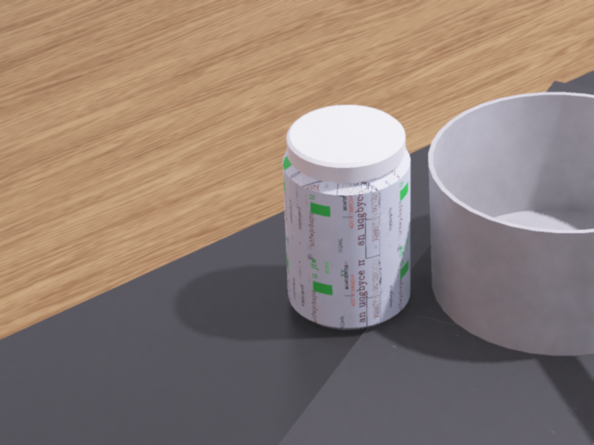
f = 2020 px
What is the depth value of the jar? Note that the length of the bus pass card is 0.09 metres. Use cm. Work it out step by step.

Physical size ≈ 14.3 cm
Endpoints: (346, 105), (346, 329)
Apparent size = 329 - 105 = 224 px
Depth = focal length · physical size / apparent size = 2020 · 14.3 / 224 = 129.0 cm
